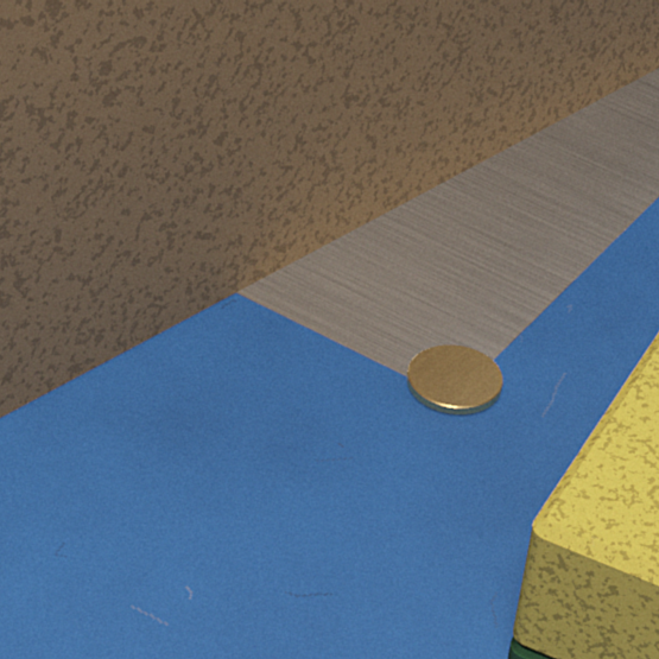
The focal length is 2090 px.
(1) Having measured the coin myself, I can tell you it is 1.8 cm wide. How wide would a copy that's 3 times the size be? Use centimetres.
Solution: 5.4 cm.
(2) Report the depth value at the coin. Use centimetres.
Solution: 39.5 cm.
